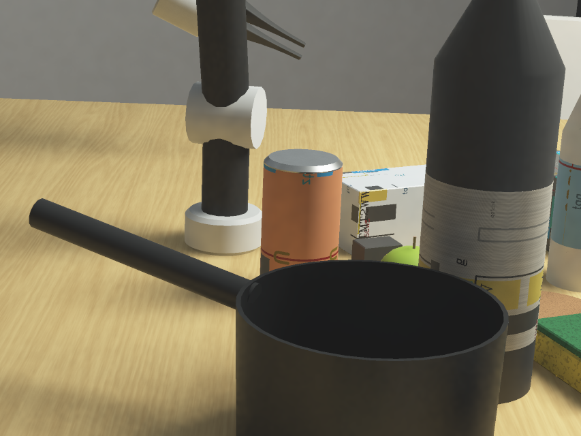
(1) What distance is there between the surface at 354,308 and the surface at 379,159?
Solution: 67.1 centimetres
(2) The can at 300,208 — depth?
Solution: 95.1 centimetres
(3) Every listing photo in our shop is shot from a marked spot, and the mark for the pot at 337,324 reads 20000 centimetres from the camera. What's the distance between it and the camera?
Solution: Roughly 82 centimetres. The 20000 centimetres figure must have the wrong number or unit.
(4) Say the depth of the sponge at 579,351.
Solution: 83.5 centimetres
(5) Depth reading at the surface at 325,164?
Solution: 95.2 centimetres
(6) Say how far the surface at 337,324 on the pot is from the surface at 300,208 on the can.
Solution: 15.7 centimetres
